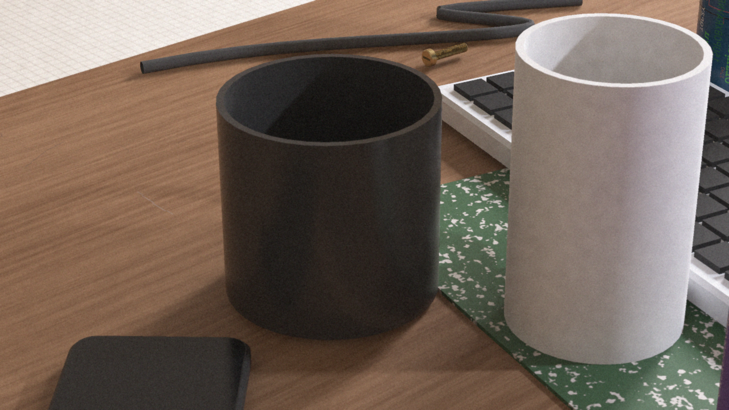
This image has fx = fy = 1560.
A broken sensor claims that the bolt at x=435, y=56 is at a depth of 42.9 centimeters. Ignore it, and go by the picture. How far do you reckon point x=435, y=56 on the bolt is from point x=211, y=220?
The Euclidean distance from point x=435, y=56 on the bolt to point x=211, y=220 measures 20.2 centimeters.
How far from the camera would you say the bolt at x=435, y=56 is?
The distance from the camera to the bolt at x=435, y=56 is 84 centimeters.
